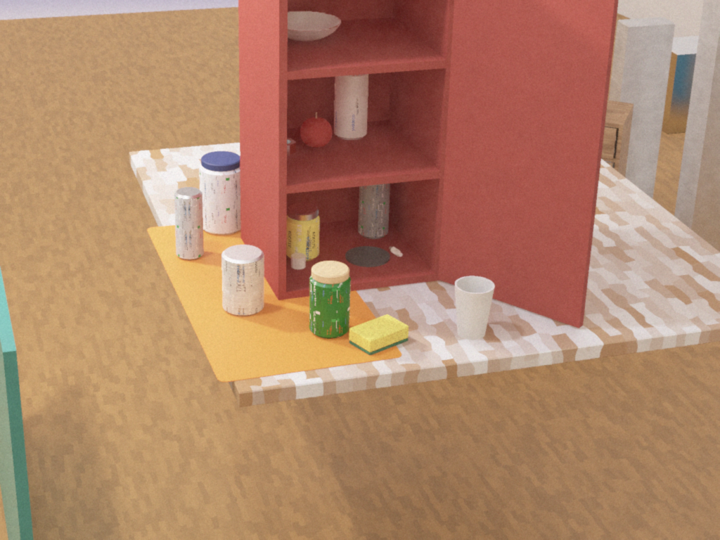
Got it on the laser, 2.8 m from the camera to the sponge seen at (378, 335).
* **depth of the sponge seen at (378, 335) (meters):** 2.8
